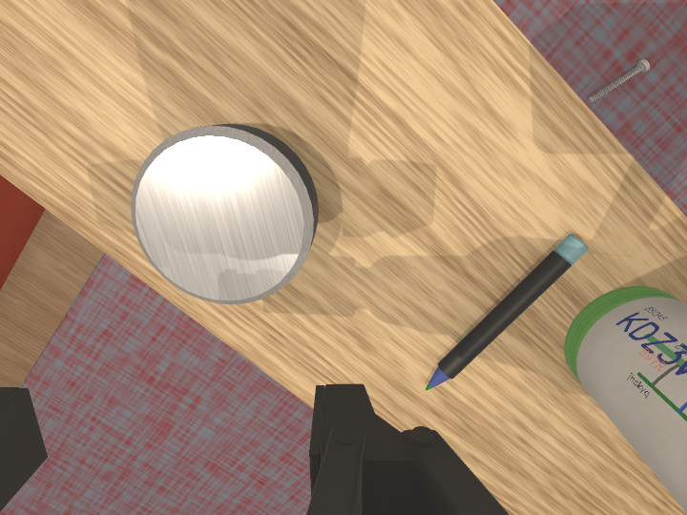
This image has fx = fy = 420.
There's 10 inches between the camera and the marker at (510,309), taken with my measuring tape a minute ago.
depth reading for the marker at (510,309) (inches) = 10
